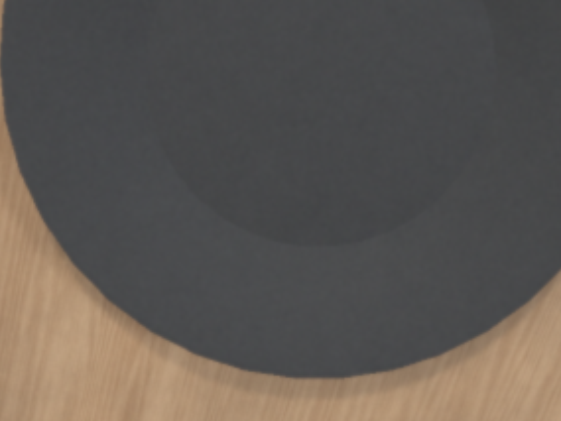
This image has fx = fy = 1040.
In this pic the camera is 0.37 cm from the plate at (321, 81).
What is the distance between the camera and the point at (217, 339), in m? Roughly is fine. 0.39m
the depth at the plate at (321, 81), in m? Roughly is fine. That 0.37 cm doesn't fit this picture. I'd estimate 0.37m.
